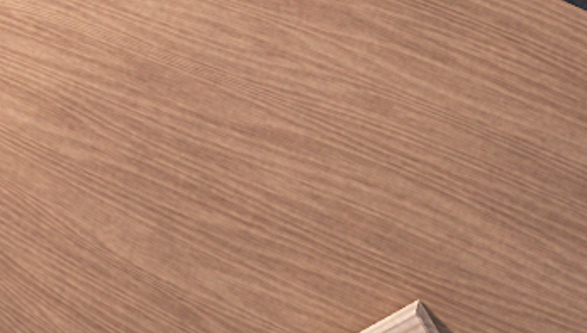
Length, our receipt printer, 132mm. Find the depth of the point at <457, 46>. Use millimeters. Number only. 238
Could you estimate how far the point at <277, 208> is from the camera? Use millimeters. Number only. 259
